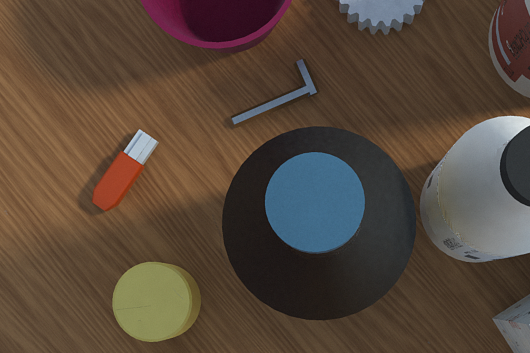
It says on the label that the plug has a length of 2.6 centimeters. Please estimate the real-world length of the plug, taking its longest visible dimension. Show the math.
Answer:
Actual size = 2.6 cm (your figure)
No estimate is needed, so the answer is 2.6 cm.
